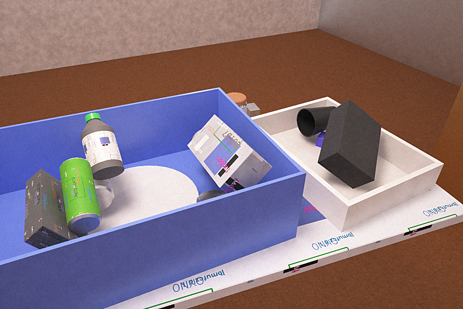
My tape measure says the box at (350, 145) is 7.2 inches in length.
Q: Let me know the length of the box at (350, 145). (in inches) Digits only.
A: 7.2
